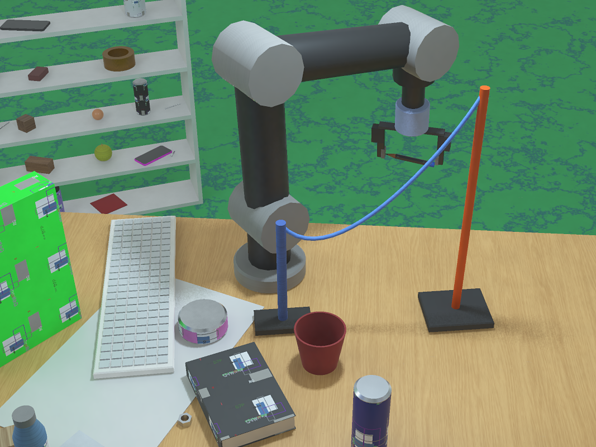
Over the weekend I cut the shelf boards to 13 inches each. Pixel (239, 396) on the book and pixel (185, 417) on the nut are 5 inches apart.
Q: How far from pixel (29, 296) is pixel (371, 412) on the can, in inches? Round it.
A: 33
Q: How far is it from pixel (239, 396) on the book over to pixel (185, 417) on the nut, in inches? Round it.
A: 5
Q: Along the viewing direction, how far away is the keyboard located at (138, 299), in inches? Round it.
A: 84
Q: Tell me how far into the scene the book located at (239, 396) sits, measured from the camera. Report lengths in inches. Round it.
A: 72
